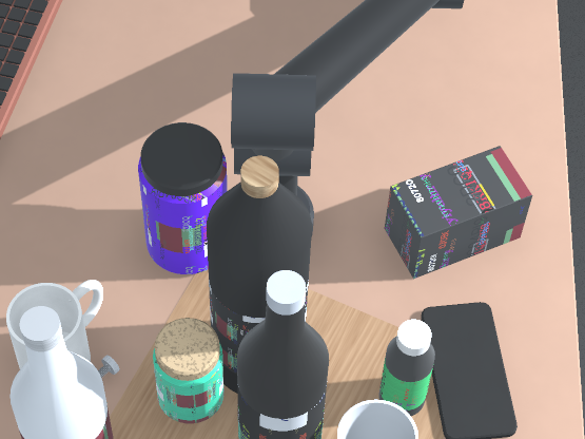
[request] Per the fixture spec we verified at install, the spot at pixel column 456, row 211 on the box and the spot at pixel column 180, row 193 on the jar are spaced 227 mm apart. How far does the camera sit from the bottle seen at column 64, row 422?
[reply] 963 mm
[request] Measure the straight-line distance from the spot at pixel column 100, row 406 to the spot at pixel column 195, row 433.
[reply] 172 mm
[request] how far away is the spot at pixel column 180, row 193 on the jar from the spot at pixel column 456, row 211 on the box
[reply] 227 mm
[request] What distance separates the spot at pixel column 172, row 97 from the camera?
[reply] 1321 mm
